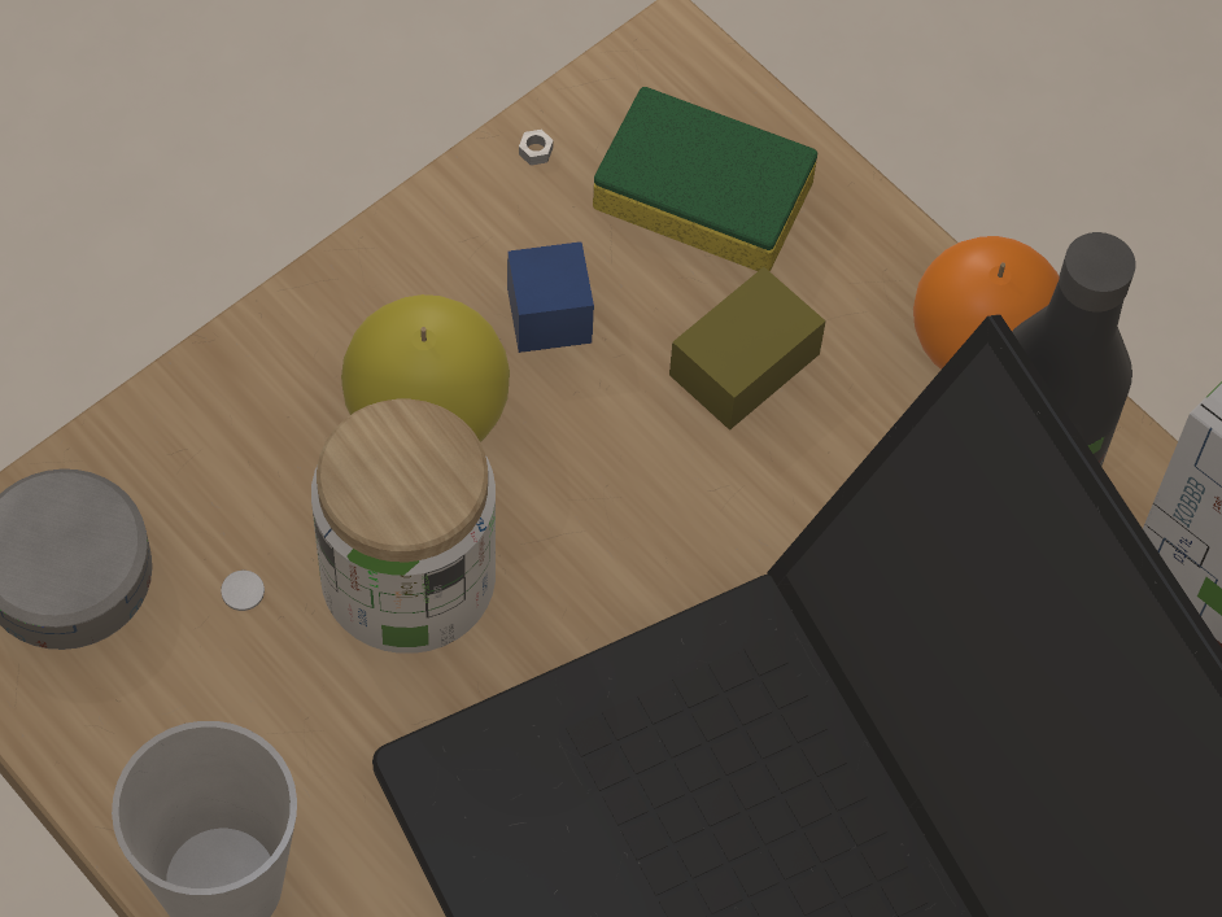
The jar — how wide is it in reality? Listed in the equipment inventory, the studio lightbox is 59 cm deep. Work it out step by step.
Depth ≈ 142.7 cm
Opposite edges: (314, 526), (494, 526)
Size in pixels = 494 - 314 = 180 px
Focal length ≈ 3090 px
Actual size = depth * size in pixels / focal length = 142.7 * 180 / 3090 = 8.3 cm
